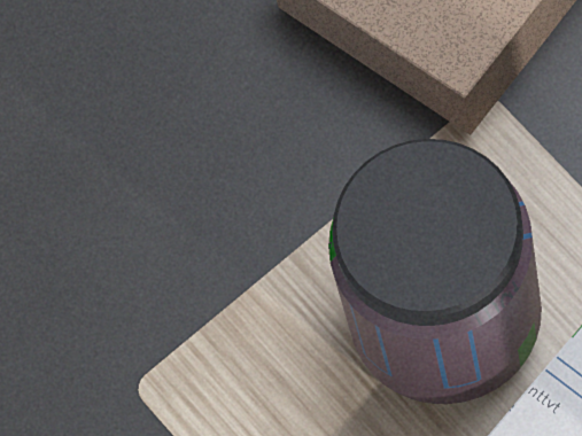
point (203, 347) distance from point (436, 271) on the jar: 0.16 metres
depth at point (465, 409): 1.51 metres
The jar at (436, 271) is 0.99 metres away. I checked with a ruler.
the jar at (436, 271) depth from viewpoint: 0.99 metres
